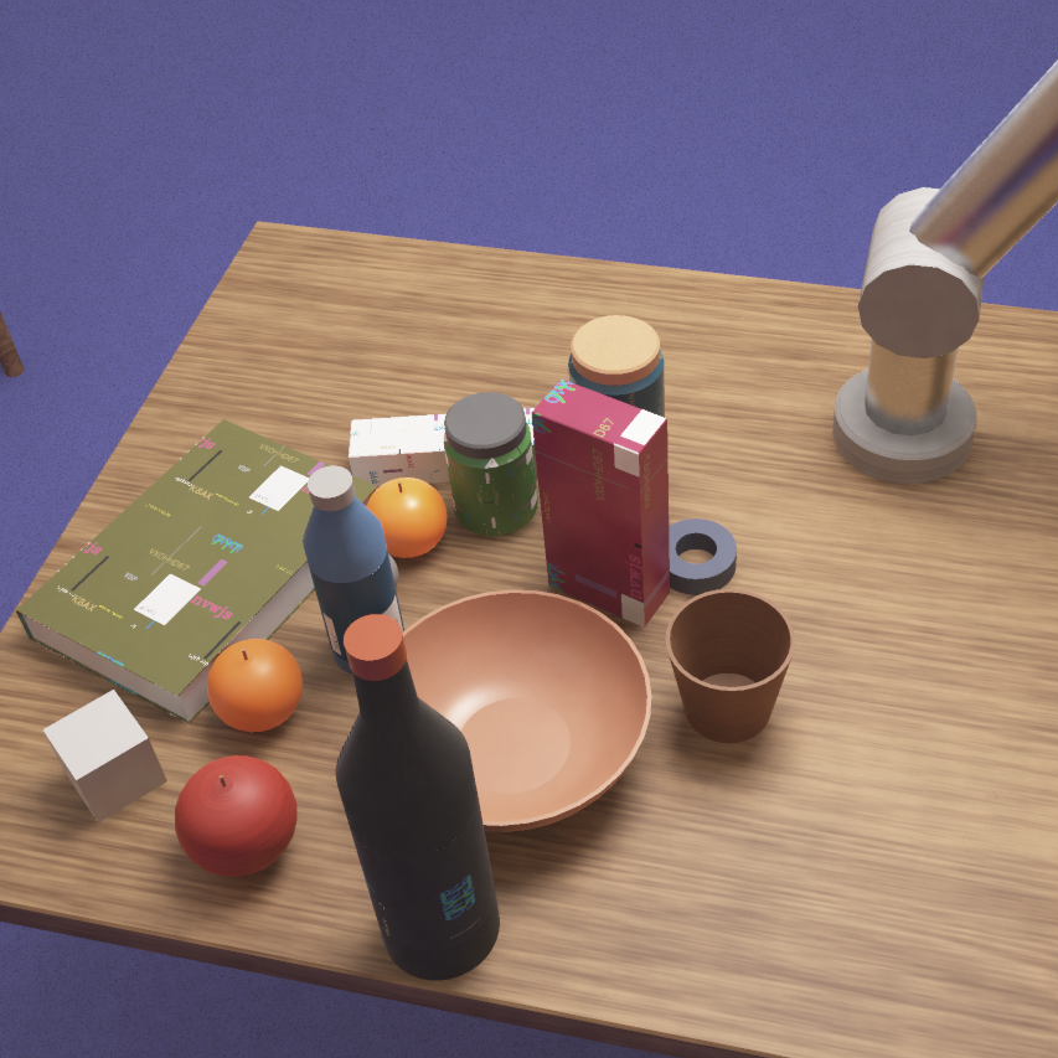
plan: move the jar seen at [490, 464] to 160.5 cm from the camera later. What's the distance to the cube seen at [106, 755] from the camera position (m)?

1.05m

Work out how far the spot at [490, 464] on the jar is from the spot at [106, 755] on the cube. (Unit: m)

0.345m

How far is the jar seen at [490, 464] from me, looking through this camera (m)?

1.184m

